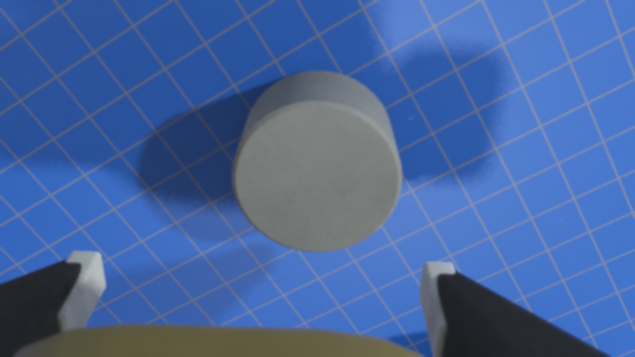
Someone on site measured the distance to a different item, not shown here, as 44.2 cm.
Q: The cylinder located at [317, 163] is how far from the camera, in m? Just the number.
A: 0.131
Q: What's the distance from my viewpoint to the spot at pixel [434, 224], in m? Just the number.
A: 0.166
